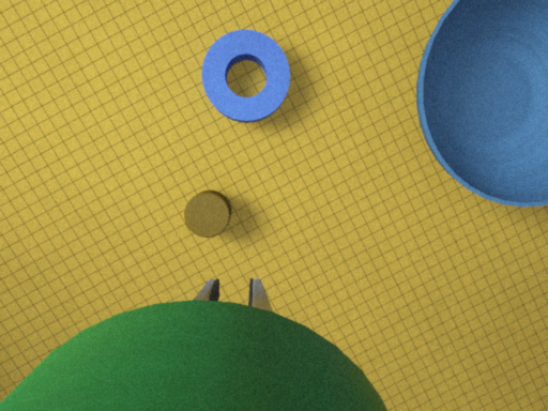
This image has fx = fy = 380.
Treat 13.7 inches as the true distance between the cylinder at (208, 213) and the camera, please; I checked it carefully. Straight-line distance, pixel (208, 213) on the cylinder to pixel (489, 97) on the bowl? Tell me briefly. 11.7 inches
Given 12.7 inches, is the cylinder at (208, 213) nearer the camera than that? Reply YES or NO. NO.
